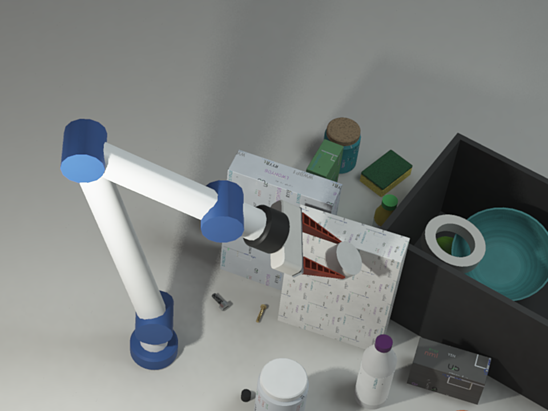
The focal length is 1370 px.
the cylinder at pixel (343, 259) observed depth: 2.3m
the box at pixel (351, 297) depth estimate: 2.46m
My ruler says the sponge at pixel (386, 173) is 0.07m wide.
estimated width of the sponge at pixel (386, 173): 0.07m
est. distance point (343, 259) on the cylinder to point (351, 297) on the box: 0.18m
